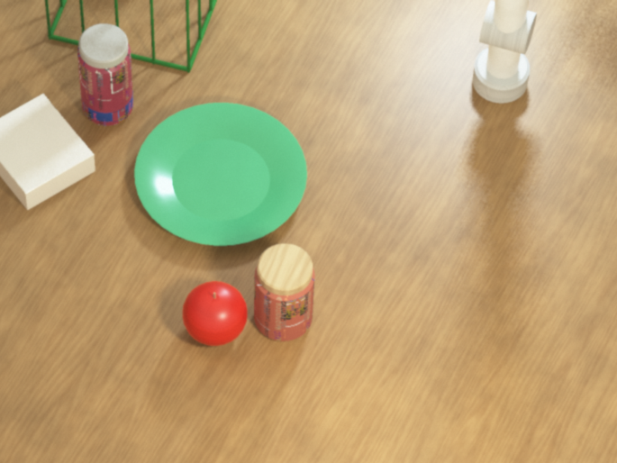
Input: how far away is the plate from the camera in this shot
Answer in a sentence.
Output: The camera sees the plate at a depth of 3.18 m.
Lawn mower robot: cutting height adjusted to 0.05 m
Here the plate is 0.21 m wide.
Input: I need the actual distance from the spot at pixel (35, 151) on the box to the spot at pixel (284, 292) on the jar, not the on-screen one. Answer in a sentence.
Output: From the spot at pixel (35, 151) on the box to the spot at pixel (284, 292) on the jar it is 0.4 m.
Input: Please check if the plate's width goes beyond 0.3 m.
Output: nope
